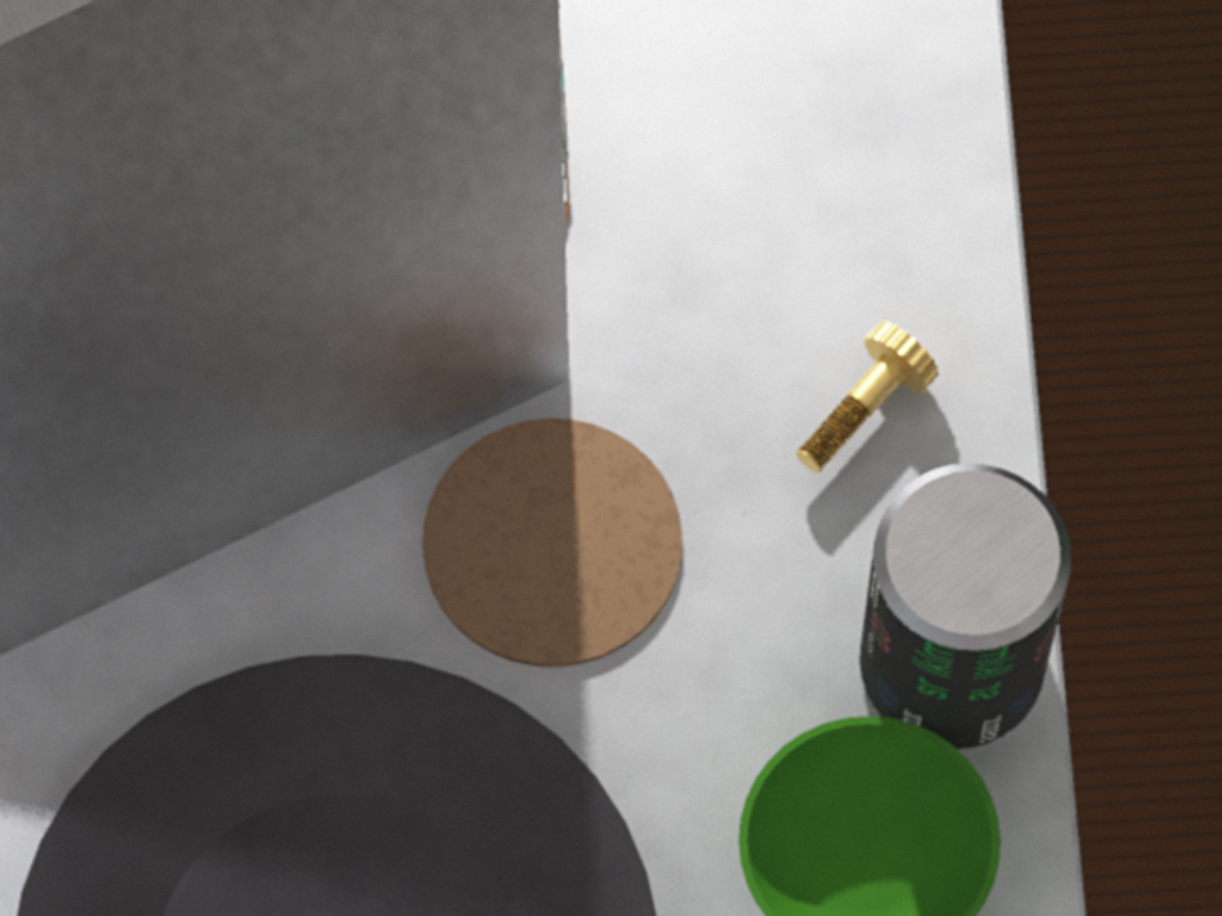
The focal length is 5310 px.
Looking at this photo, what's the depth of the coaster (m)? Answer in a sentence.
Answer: It's 1.9 m away.
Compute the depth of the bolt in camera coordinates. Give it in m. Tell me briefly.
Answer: Roughly 1.9 m.
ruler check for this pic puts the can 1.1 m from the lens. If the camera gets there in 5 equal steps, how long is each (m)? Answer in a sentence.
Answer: Going by the figure you gave, it's 0.22 m.
